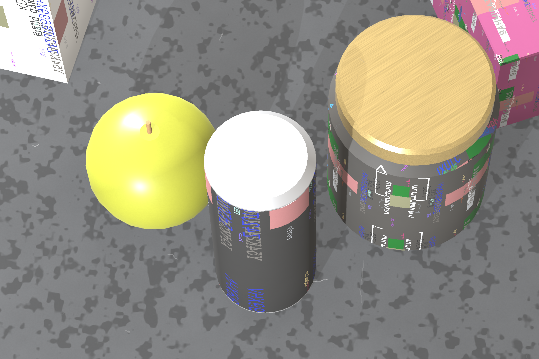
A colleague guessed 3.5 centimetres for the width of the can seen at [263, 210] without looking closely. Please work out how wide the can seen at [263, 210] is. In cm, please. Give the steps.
Depth ~ 92.1 cm
Edges: (209, 212), (316, 212)
Size in pixels = 316 - 209 = 107 px
Focal length ~ 1900 px
True size = depth * size in pixels / focal length = 92.1 * 107 / 1900 = 5.2 cm
